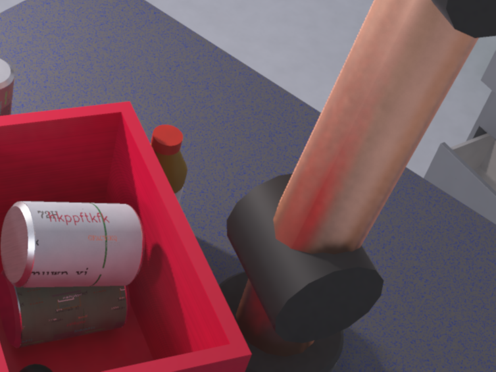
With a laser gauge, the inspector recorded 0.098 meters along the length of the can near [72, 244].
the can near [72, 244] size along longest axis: 0.098 meters
